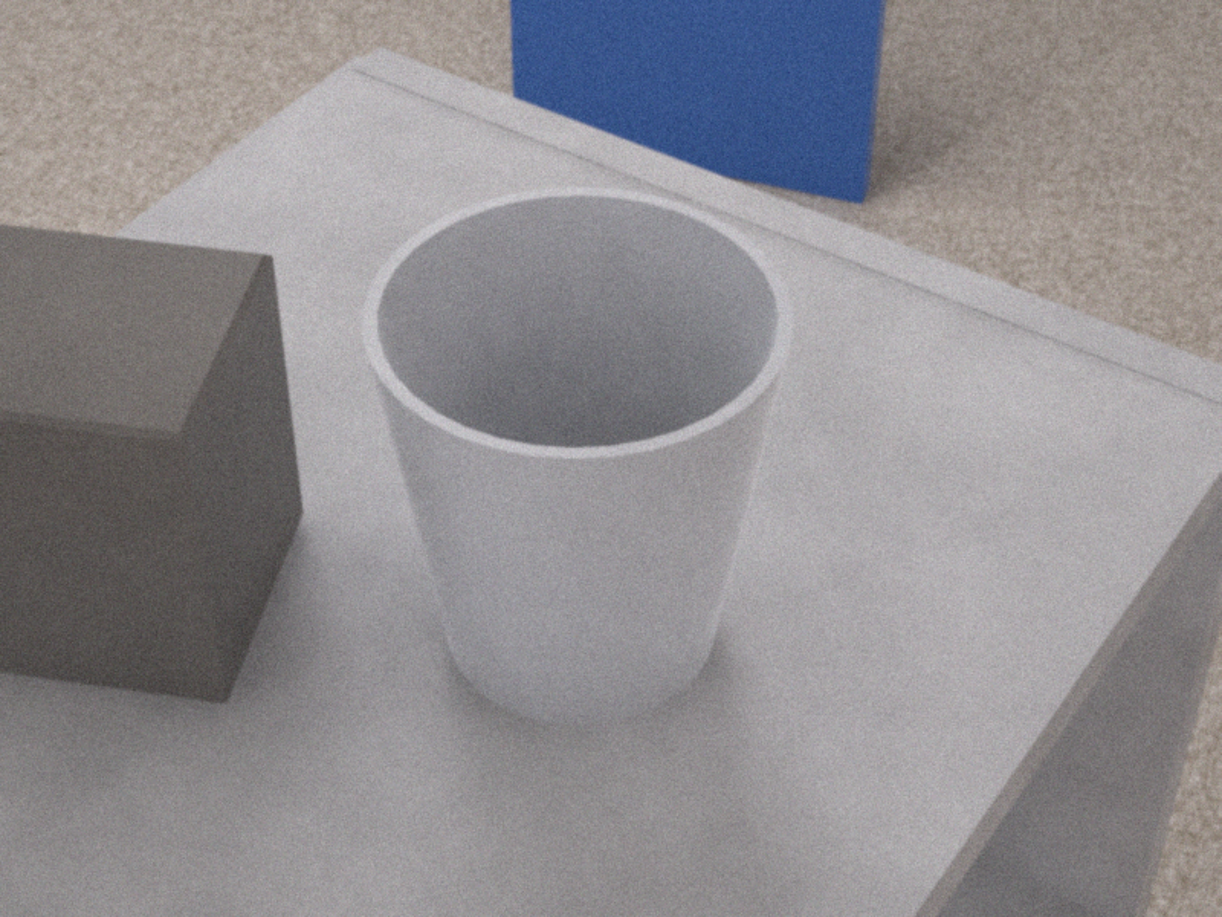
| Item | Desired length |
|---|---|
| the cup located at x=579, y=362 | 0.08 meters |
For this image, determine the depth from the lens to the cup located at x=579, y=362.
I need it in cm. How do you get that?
True span ≈ 11.1 cm
Edge pixels: (540, 190), (681, 690)
Span in pixels = sqrt((681 - 540)^2 + (690 - 190)^2) = 520 px
Focal length ≈ 2340 px
Distance from the camera = focal length * true span / span in pixels = 2340 * 11.1 / 520 = 50.0 cm
